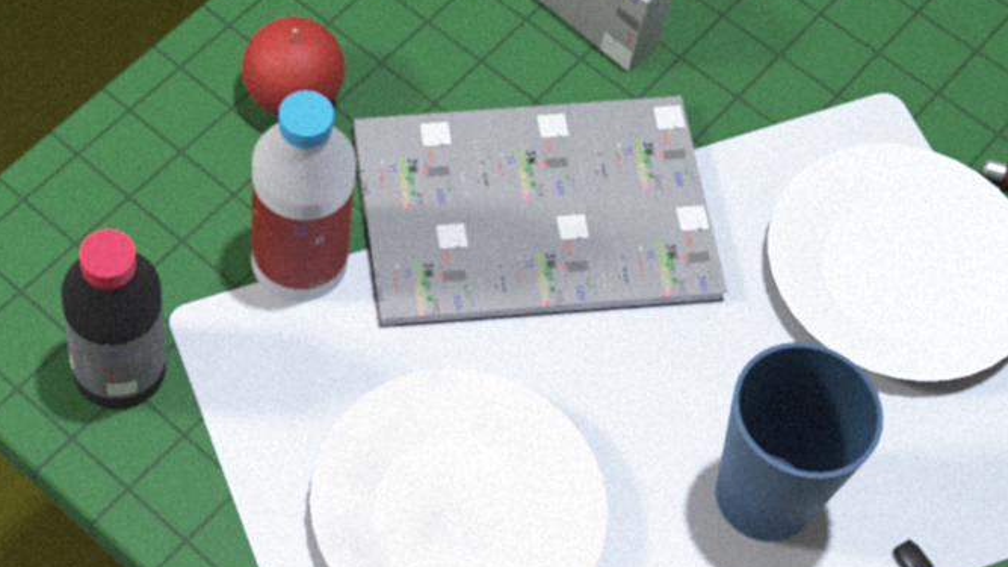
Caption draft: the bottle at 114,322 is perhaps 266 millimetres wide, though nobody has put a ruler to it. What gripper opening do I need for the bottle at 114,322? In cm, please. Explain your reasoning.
Distance from the camera ≈ 119.2 cm
Endpoints: (65, 323), (163, 315)
Size in the image = sqrt((163 - 65)^2 + (323 - 315)^2) = 98 px
Focal length ≈ 2150 px
Physical size = distance from the camera * size in the image / focal length = 119.2 * 98 / 2150 = 5.4 cm
